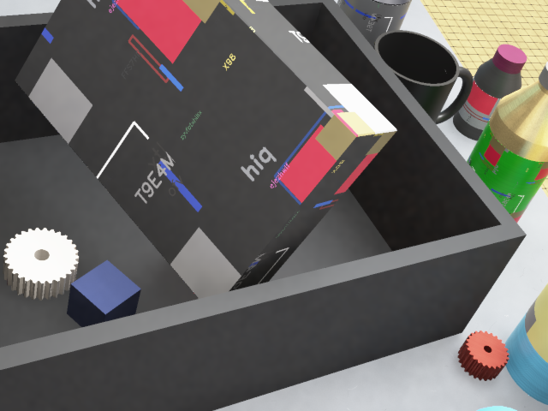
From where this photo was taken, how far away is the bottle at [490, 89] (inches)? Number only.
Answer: 34.5
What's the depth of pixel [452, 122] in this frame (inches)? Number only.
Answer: 36.6
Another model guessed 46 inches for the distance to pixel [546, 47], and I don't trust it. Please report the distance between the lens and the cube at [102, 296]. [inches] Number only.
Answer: 24.5
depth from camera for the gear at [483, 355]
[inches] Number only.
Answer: 27.4
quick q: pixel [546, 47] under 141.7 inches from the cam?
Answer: yep
